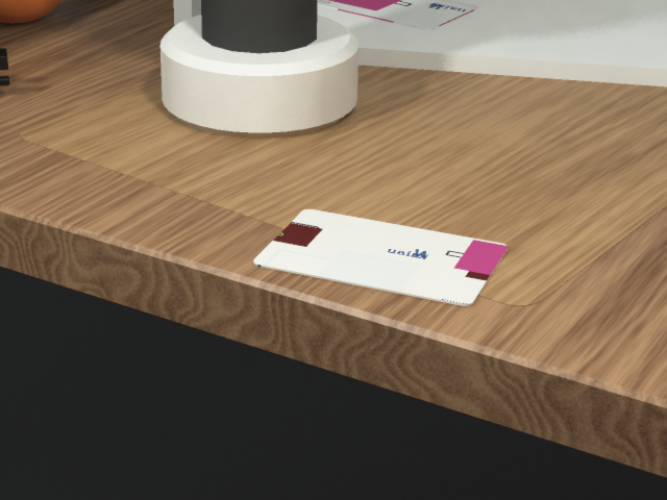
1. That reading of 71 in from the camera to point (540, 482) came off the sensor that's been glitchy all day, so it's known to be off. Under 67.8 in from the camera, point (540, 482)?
Yes.
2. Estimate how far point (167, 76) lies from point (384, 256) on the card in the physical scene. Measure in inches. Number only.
6.8
